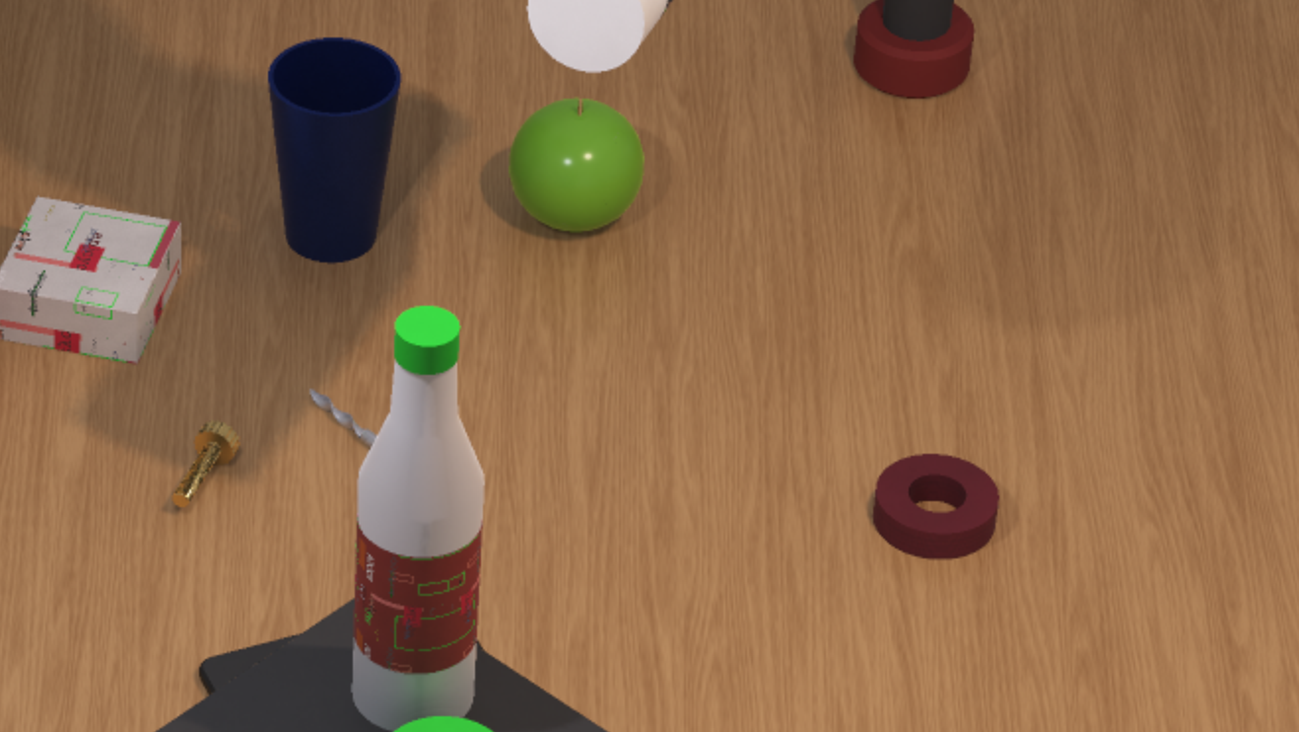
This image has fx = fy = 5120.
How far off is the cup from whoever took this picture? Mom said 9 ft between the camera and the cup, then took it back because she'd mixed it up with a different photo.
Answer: about 10 ft
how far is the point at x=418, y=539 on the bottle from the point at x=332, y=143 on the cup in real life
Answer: about 2 ft
